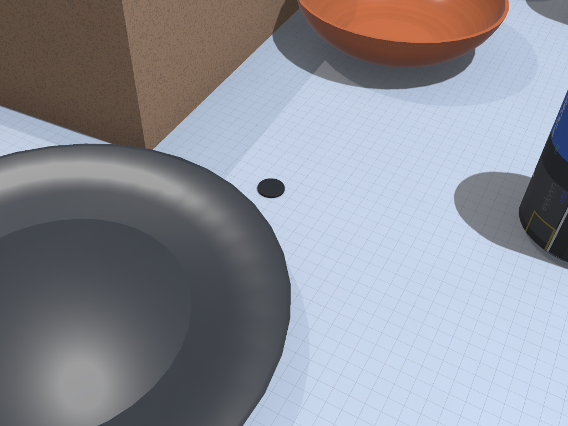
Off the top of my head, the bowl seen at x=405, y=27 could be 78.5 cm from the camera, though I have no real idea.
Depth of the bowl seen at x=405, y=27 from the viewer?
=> 58.2 cm
